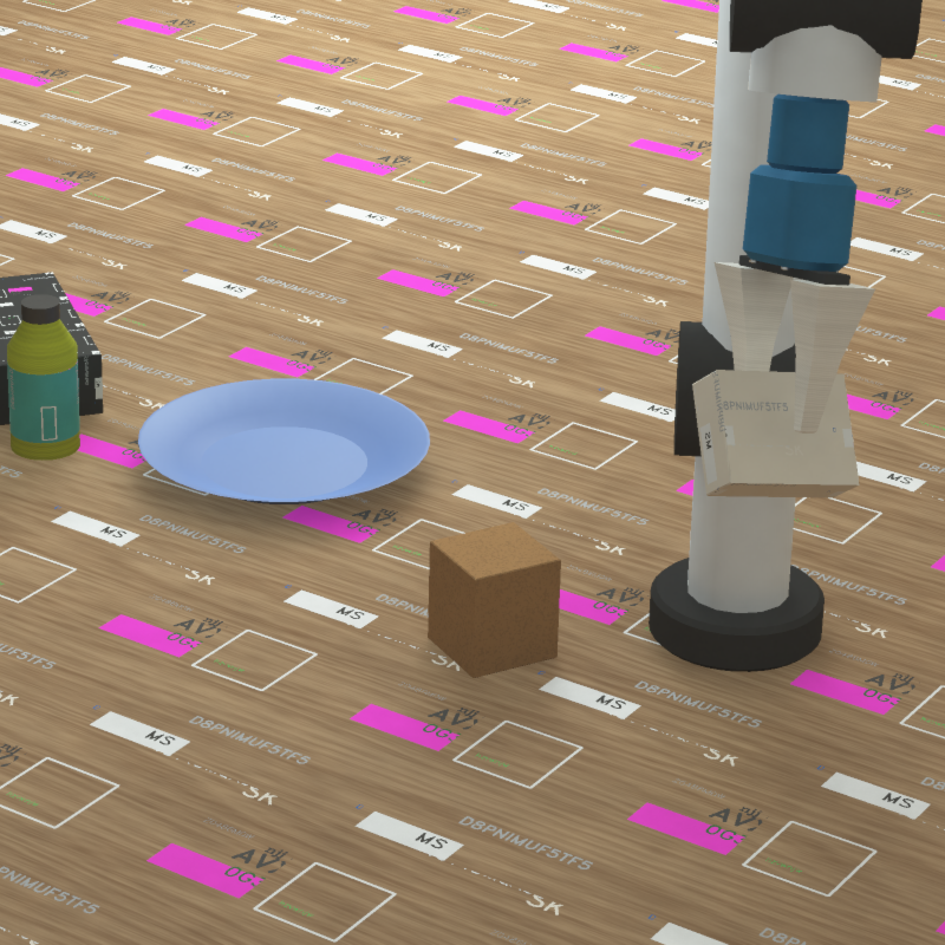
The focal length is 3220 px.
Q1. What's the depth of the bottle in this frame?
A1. 2.52 m

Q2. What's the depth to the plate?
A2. 2.58 m

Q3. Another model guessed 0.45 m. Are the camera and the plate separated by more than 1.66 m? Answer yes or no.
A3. Yes

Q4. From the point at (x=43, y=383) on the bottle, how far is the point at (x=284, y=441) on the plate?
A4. 0.2 m

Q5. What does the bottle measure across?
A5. 0.05 m

